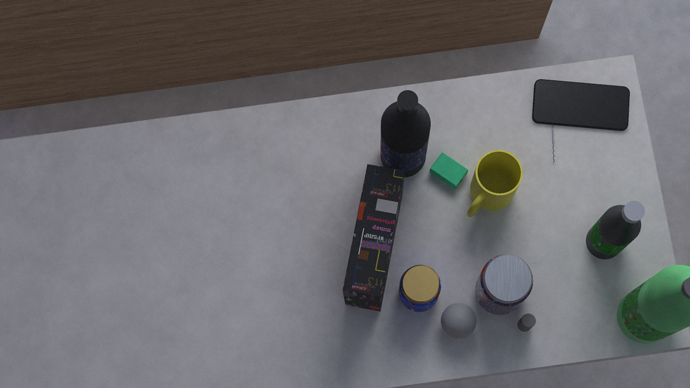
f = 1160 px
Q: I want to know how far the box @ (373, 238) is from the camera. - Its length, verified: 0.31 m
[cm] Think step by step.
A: Actual size ≈ 31.0 cm (given)
Edges: (360, 307), (386, 167)
Size in pixels = √((386 - 360)² + (307 - 167)²) = 142 px
Depth = focal length · actual size / size in pixels = 1160 · 31.0 / 142 = 253.2 cm
